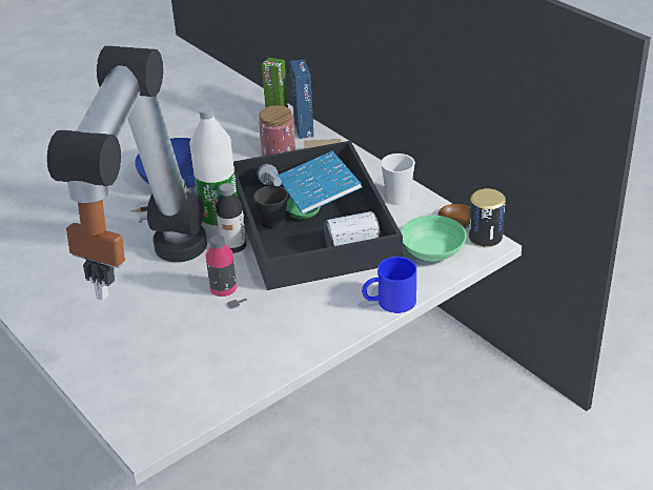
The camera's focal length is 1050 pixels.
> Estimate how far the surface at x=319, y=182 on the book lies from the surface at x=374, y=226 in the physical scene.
Around 0.18 m.
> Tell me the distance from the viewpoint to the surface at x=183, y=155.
About 2.61 m from the camera.
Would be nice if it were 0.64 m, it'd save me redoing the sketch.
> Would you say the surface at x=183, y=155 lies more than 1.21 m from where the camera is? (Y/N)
Y
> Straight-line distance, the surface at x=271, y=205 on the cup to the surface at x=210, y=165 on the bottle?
Close to 0.17 m.
